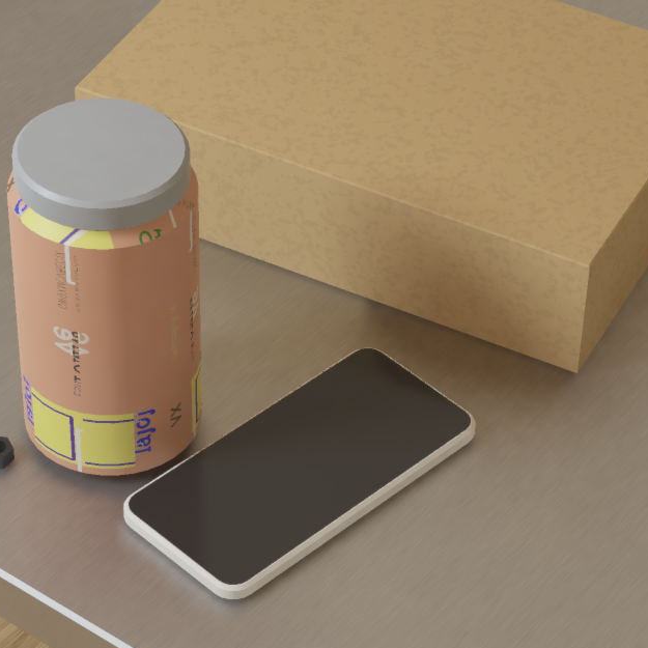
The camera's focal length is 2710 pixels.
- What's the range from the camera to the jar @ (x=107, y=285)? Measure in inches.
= 42.1
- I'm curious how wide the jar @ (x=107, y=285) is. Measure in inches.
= 2.9
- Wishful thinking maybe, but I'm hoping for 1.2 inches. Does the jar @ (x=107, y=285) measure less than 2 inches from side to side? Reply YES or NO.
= NO
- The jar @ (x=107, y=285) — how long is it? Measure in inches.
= 6.3
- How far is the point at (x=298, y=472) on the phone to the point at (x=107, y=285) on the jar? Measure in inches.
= 5.1
